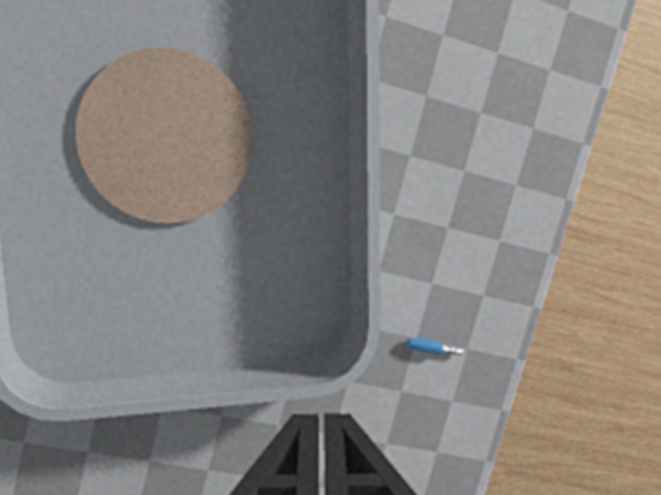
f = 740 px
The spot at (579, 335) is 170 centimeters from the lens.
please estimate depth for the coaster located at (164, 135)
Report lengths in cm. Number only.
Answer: 47.3
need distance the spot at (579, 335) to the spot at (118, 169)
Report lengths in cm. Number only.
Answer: 144.1
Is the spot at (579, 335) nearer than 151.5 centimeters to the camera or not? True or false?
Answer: False.
